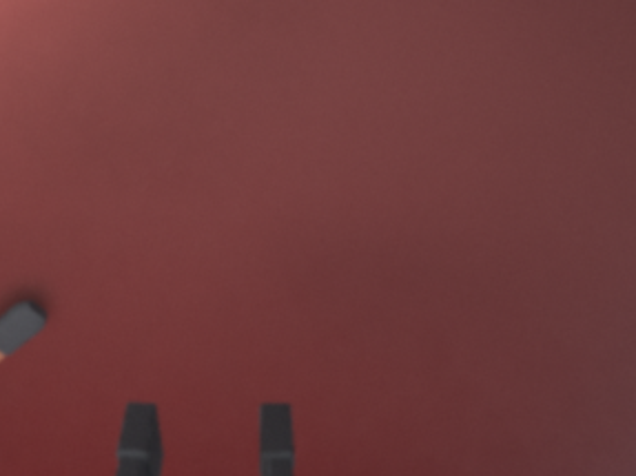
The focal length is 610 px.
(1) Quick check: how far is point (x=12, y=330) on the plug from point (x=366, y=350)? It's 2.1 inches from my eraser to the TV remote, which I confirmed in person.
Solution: about 7.2 inches
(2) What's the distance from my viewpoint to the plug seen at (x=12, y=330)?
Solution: about 9.6 inches
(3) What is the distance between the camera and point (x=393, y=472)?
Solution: about 16.4 inches
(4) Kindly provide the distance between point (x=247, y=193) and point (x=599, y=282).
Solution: about 9.3 inches
